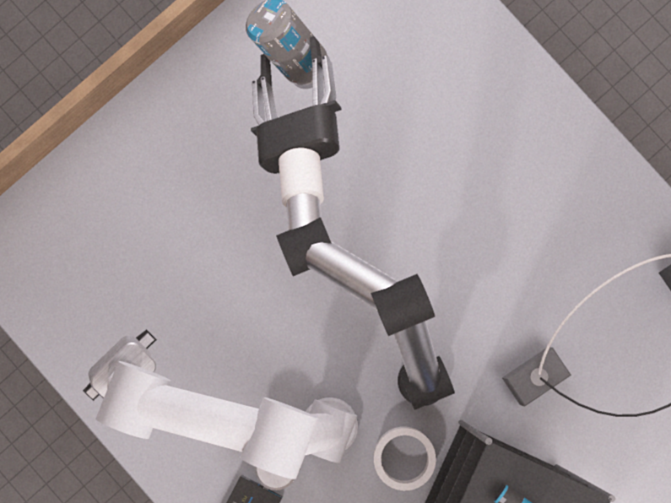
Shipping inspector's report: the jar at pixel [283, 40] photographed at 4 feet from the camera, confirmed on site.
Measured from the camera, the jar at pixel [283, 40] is 4 feet away.
